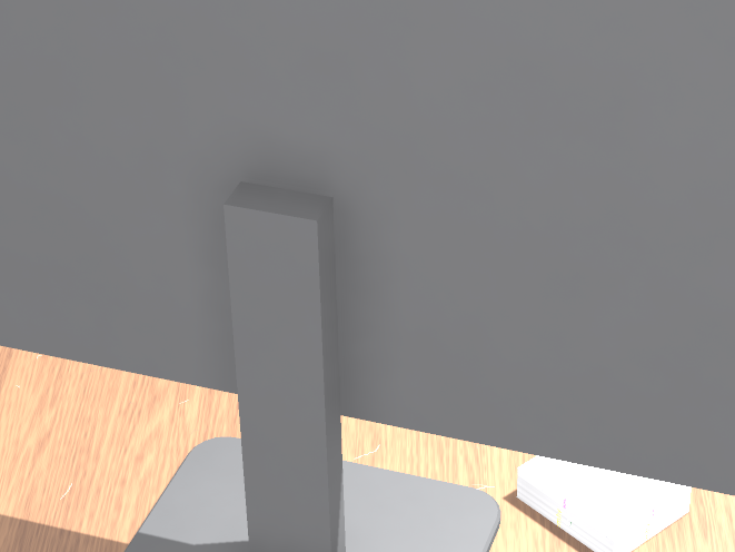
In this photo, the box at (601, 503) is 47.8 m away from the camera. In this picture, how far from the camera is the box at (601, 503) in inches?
47.8 m can't be right. It looks like about 47.8 in.
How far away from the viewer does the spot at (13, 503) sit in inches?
Approximately 49.9 in.
